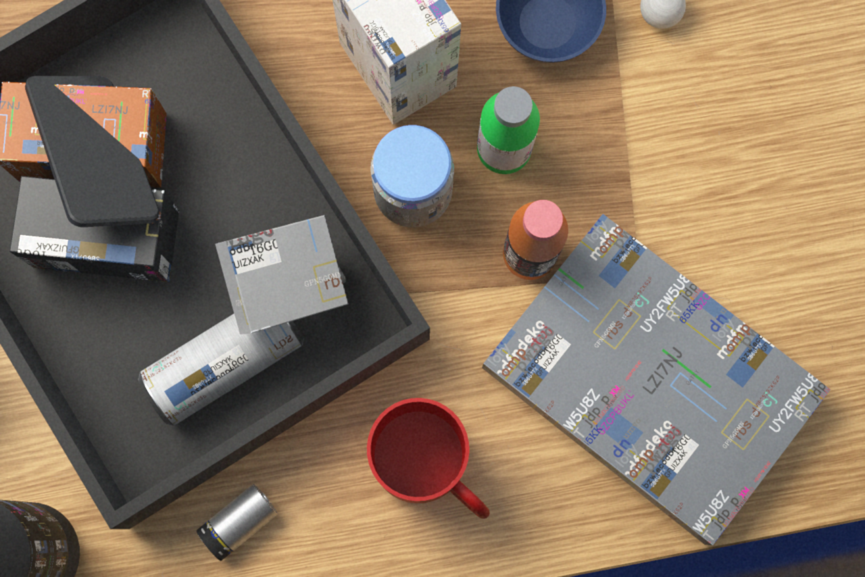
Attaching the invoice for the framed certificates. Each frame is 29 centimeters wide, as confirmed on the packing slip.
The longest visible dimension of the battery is 6.3 centimeters.
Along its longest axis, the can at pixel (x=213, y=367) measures 11.6 centimeters.
